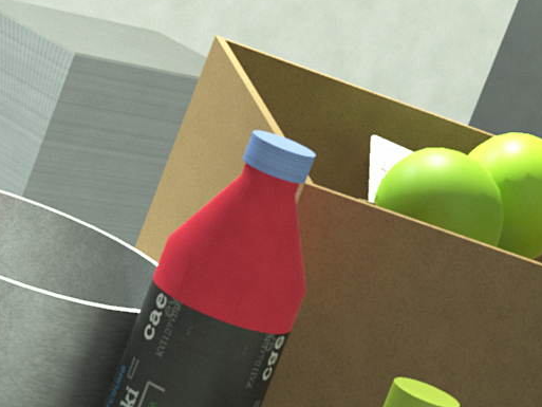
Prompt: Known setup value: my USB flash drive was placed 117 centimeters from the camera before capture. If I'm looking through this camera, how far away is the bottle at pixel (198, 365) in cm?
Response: Roughly 113.8 centimeters.

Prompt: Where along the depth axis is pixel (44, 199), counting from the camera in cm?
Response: I'd say 397.2 centimeters.

